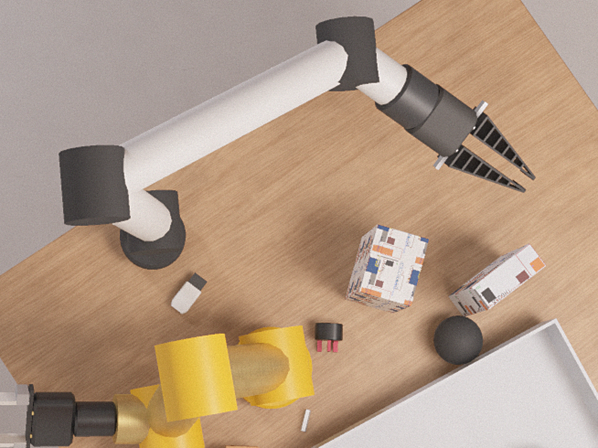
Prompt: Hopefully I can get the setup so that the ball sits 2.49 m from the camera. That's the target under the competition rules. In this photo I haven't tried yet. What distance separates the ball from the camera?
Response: 2.25 m.

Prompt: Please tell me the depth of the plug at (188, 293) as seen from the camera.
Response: 2.29 m.

